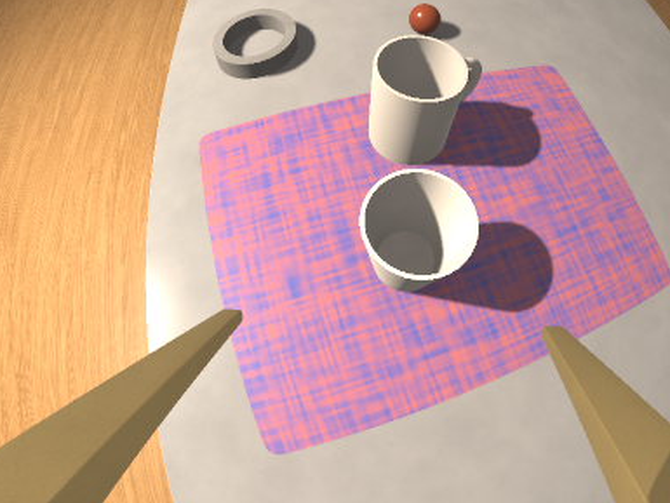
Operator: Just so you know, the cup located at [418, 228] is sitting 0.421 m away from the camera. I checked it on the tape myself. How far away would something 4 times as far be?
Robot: That comes to 1.684 m.
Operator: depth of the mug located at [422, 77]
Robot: 0.44 m from the camera.
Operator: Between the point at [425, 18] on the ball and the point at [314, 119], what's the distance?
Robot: It comes to 0.23 m.
